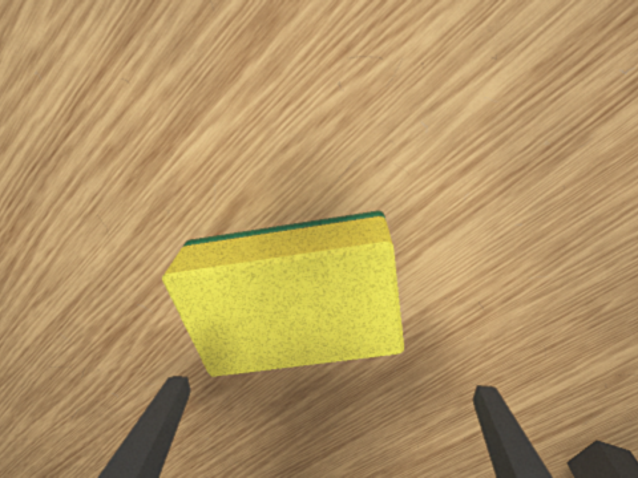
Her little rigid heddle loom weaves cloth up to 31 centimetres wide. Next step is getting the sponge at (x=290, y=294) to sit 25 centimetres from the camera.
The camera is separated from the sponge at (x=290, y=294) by 17.9 centimetres.
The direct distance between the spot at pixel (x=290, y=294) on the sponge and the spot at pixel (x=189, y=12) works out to 12.6 centimetres.
